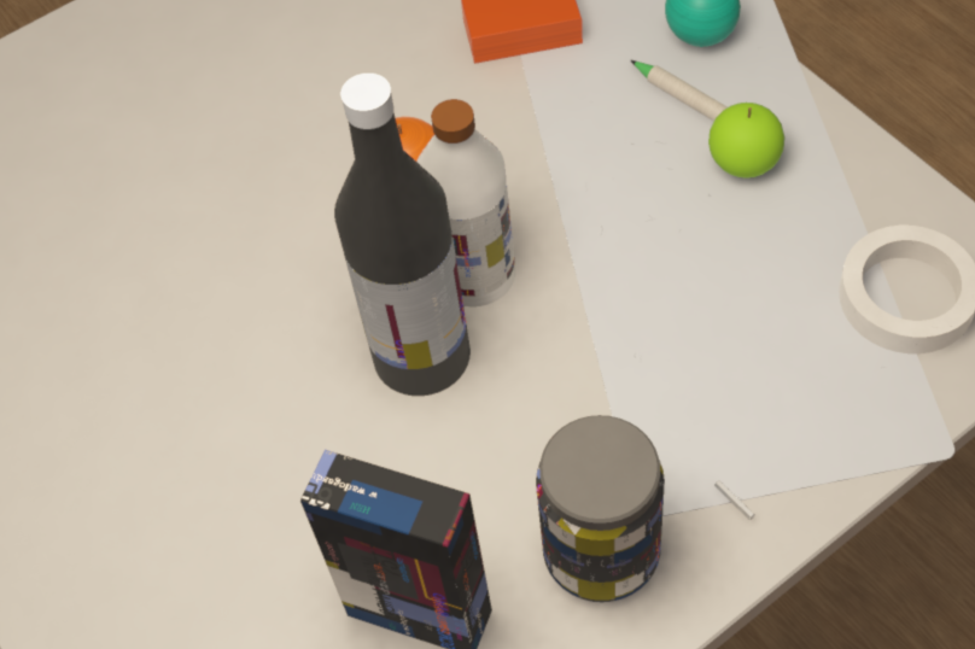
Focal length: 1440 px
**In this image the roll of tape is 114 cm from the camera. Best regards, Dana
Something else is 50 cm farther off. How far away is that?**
It works out to 164 cm.

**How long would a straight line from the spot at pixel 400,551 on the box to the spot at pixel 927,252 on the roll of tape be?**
The direct distance between the spot at pixel 400,551 on the box and the spot at pixel 927,252 on the roll of tape works out to 51.1 cm.

